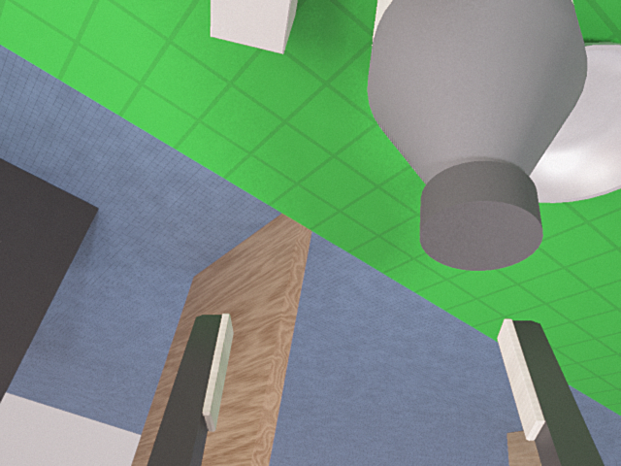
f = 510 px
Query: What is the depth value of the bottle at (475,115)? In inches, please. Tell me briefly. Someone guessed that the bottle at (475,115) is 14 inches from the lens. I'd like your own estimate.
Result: About 5.3 inches from the camera.
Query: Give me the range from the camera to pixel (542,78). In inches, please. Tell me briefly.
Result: I'd estimate 5.4 inches.
